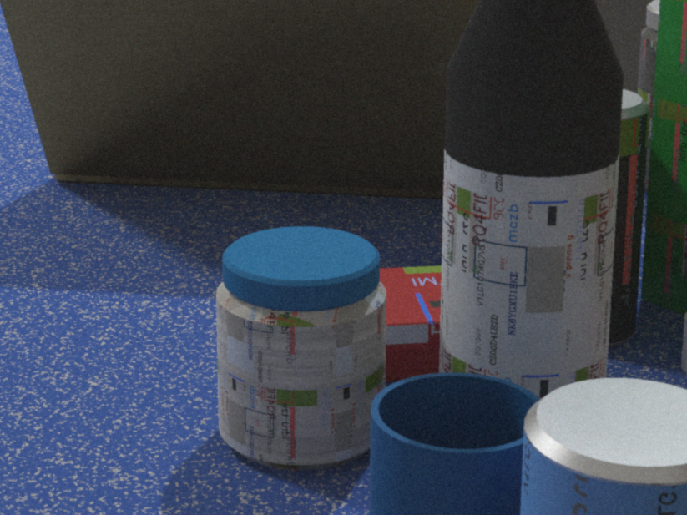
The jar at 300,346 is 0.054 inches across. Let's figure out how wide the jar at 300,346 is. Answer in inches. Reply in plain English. About 3 inches, going by the photo. Is 0.054 inches a typo?
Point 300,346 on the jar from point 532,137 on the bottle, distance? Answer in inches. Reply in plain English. My estimate is 5.6 inches.
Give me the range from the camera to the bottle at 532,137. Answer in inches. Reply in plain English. Looks like 27 inches.
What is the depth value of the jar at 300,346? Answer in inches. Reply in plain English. 28.9 inches.
